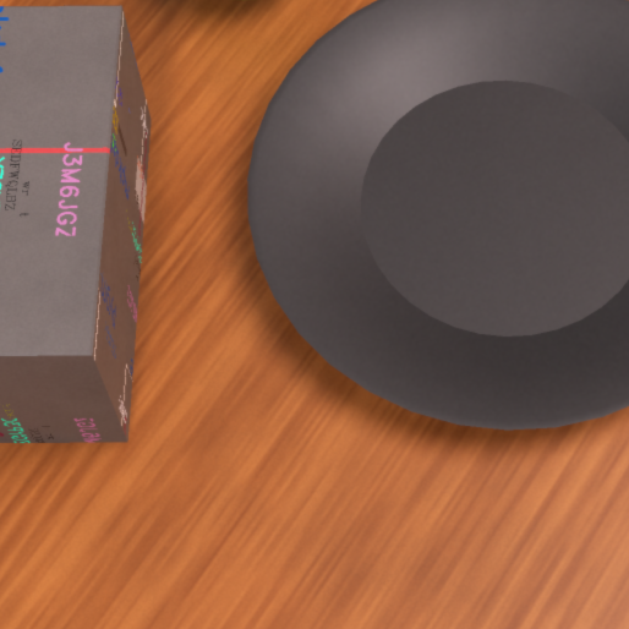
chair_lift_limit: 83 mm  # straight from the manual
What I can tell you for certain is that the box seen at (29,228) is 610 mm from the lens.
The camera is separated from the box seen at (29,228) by 610 mm.
